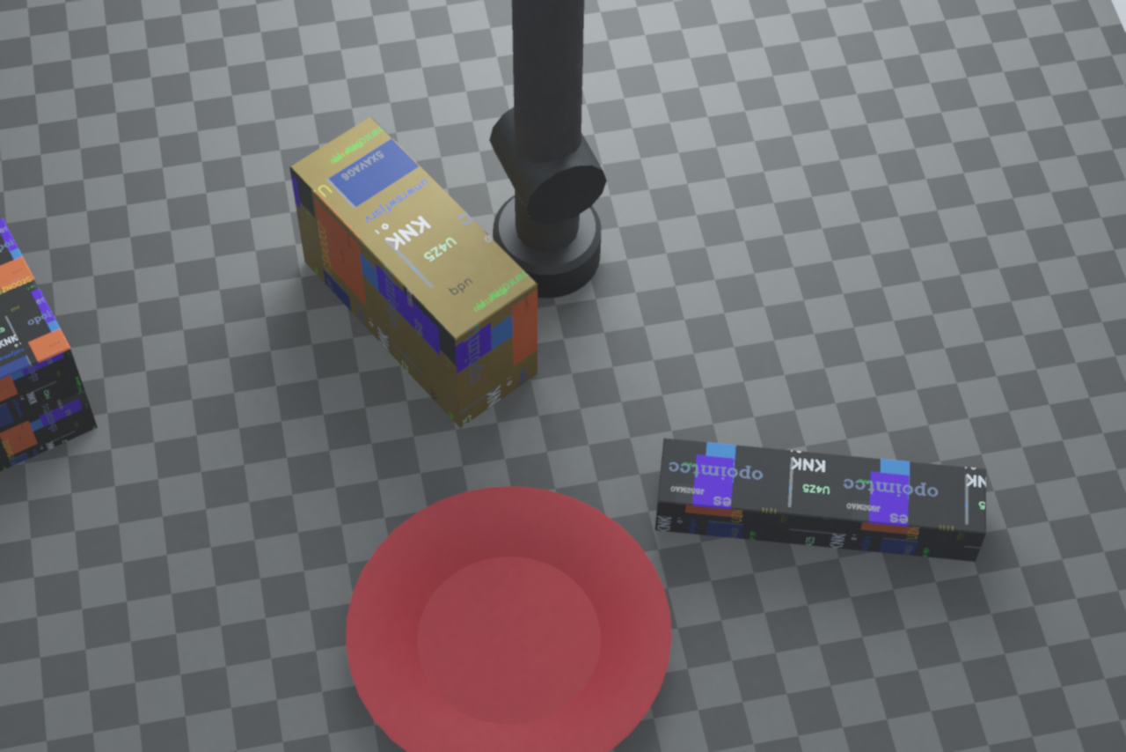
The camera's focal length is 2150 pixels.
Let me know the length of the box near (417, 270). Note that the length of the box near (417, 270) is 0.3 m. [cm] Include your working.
True size ≈ 30.0 cm (from the question)
No estimate is needed, so the answer is 30.0 cm.
